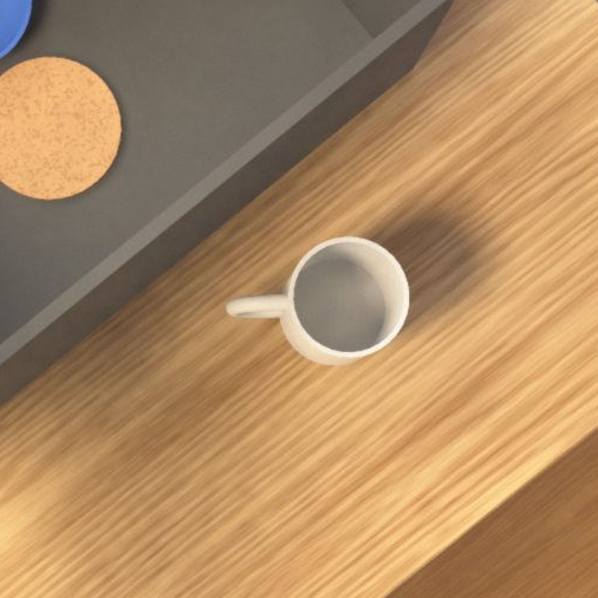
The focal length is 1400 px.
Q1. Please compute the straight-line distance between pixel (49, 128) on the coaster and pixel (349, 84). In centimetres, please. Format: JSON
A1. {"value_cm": 23.4}

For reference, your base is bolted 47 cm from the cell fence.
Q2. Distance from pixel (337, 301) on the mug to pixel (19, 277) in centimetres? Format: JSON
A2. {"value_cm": 21.2}

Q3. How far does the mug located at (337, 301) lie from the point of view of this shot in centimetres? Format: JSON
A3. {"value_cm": 93.4}

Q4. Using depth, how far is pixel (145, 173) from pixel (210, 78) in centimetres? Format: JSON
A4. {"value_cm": 7.7}

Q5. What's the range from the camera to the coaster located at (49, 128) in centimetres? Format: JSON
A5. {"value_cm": 92.7}

